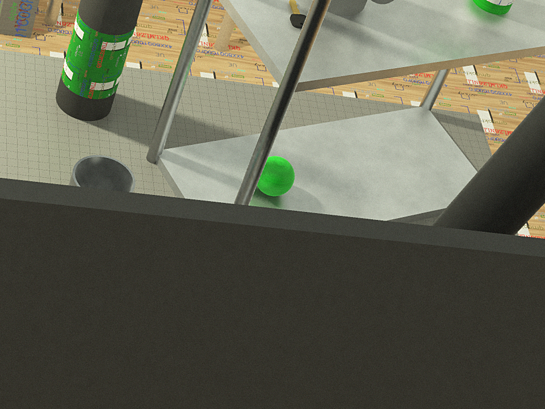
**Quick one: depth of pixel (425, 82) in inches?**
About 138.9 inches.

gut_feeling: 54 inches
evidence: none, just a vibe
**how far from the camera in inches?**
About 138.9 inches.

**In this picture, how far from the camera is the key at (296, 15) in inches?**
About 70.9 inches.

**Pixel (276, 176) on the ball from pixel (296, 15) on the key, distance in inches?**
About 10 inches.

